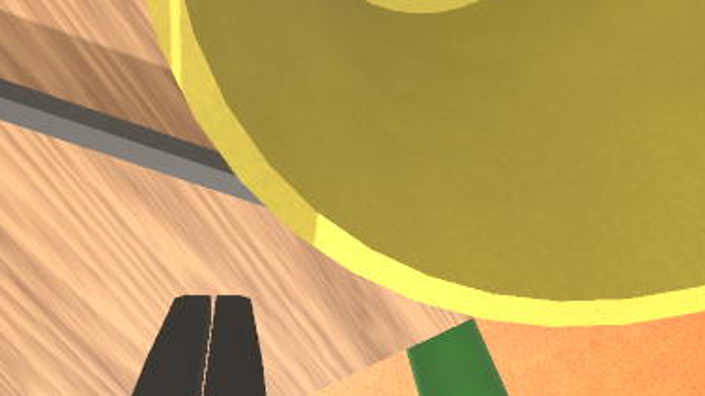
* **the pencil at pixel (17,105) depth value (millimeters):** 124
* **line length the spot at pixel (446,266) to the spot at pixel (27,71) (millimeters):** 104
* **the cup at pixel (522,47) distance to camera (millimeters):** 112
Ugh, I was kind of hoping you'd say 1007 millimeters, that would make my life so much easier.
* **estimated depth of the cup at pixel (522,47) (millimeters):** 112
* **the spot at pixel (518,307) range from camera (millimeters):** 68
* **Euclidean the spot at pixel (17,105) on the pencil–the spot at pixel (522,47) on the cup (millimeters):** 95
